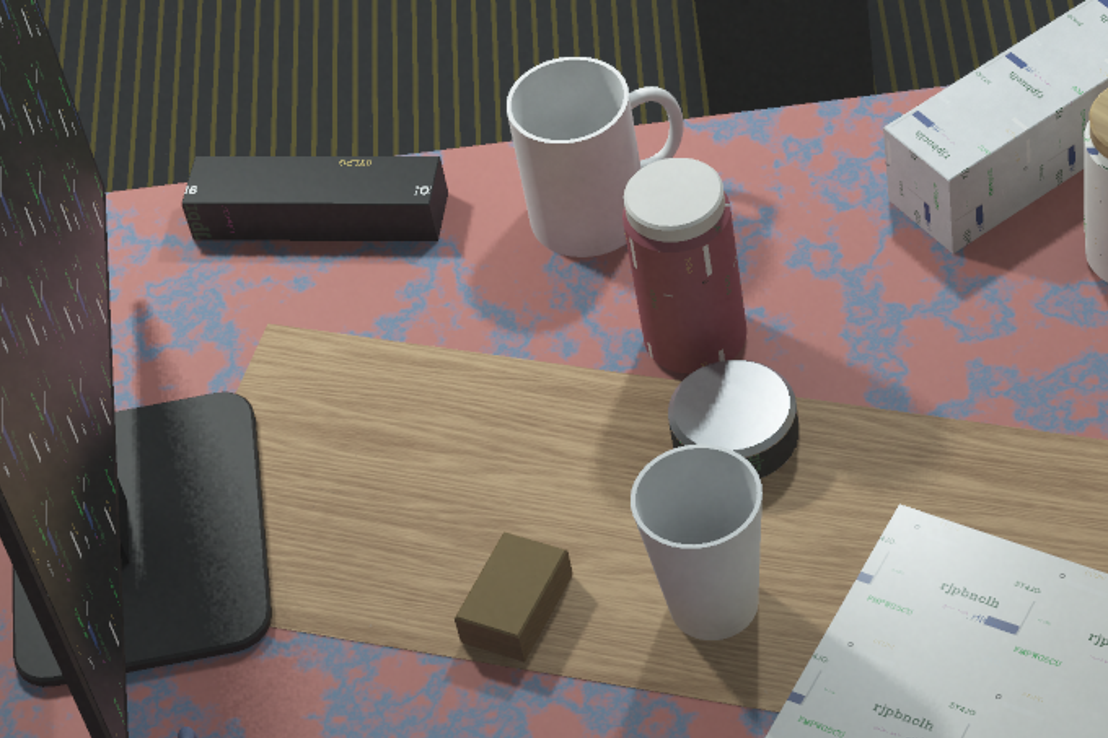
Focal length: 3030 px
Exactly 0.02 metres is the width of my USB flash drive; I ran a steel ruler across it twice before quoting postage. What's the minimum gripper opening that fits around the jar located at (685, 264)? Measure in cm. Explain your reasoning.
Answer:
Depth ≈ 199.1 cm
Opposite edges: (633, 273), (736, 256)
Size in pixels = sqrt((736 - 633)^2 + (273 - 256)^2) = 104 px
True size = depth * size in pixels / focal length = 199.1 * 104 / 3030 = 6.8 cm
